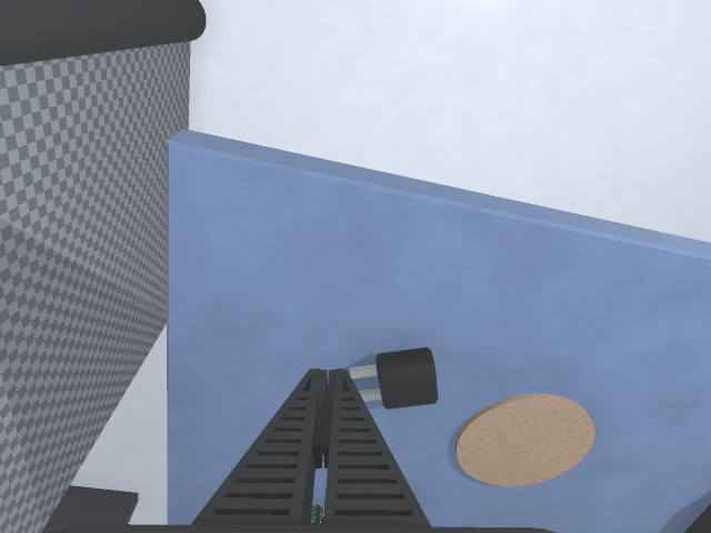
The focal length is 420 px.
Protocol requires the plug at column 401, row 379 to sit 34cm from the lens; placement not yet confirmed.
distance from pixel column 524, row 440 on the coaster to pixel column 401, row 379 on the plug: 13.2cm
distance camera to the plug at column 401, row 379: 26cm
